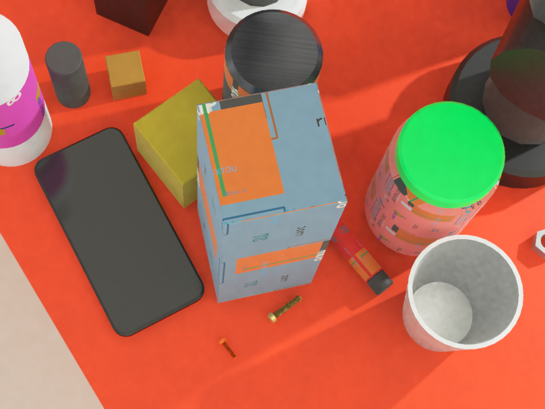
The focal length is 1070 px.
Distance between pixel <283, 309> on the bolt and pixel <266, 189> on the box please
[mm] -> 206 millimetres.
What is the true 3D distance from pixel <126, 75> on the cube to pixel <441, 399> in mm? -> 334 millimetres.
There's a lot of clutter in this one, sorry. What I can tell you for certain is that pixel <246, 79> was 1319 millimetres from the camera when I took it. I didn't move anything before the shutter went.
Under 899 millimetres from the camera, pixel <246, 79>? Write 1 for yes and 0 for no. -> 0
